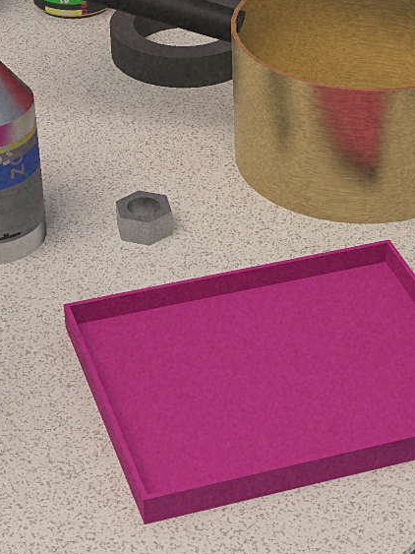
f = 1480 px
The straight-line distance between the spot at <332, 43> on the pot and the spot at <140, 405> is 35.9 centimetres.
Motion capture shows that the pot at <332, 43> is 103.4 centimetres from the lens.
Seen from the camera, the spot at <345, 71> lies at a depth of 104.7 centimetres.
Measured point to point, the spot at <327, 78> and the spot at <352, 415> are 34.4 centimetres apart.
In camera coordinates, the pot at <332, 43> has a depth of 103.4 centimetres.
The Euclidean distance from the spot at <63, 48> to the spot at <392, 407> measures 46.1 centimetres.
